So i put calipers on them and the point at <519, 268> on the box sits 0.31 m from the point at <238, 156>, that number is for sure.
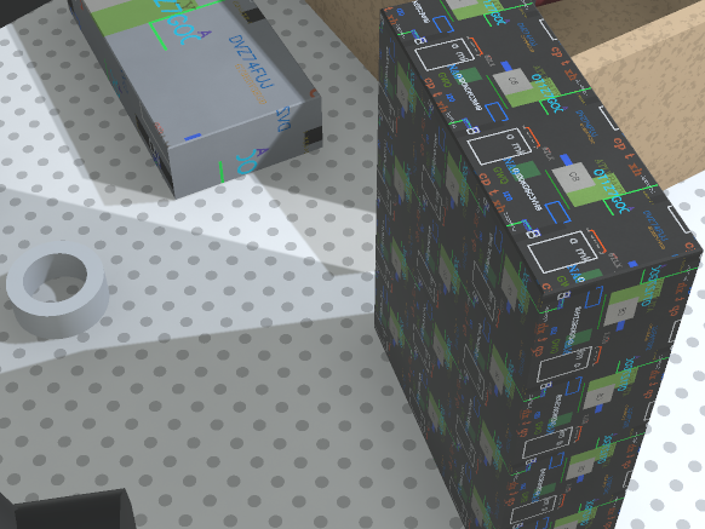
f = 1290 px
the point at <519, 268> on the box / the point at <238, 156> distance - 0.31 m
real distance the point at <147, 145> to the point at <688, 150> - 0.29 m
